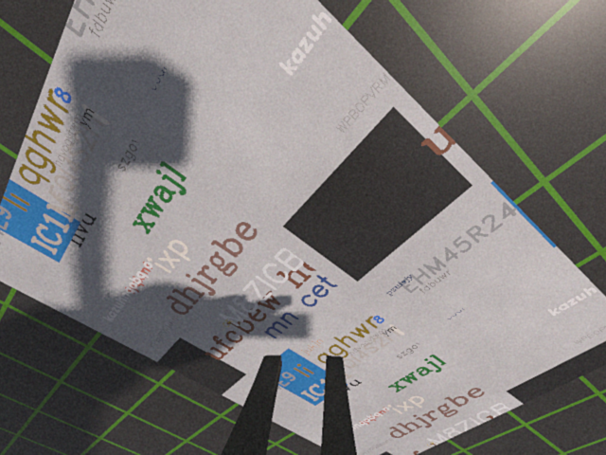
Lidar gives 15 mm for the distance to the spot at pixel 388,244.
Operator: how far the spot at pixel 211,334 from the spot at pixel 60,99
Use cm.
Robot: 13.4 cm
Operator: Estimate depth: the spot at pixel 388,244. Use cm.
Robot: I think there's been a mix-up: it looks like 15.1 cm, not 15 mm.
